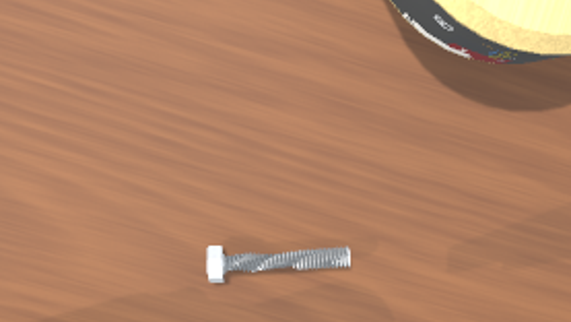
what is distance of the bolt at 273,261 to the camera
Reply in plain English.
The distance between the lens and the bolt at 273,261 is 169 millimetres.
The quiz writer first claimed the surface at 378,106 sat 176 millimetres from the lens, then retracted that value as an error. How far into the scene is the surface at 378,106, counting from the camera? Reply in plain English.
The depth at the surface at 378,106 is 174 millimetres.
